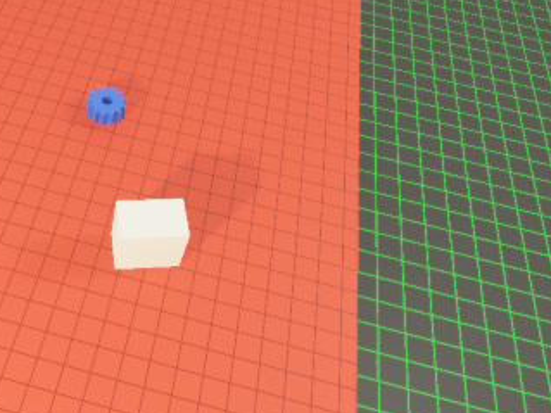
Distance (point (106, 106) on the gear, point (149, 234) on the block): 0.14 meters
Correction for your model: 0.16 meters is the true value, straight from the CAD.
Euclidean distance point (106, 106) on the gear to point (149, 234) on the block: 0.16 meters
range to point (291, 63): 0.67 meters
